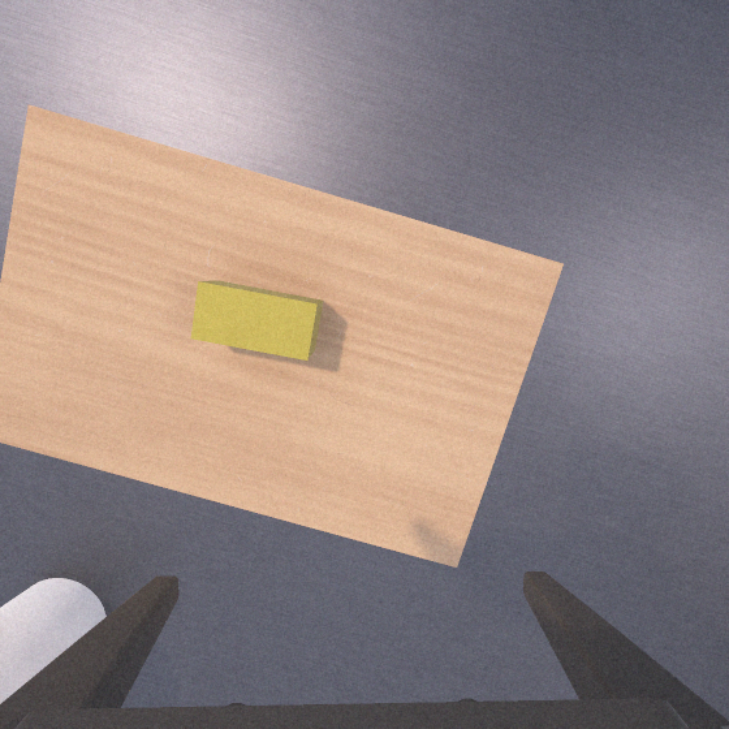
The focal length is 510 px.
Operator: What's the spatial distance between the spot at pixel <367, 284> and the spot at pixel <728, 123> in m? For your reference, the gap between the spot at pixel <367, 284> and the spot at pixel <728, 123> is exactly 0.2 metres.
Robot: 0.2
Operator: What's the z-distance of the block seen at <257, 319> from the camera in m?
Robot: 0.25
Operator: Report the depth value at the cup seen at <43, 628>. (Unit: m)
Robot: 0.27
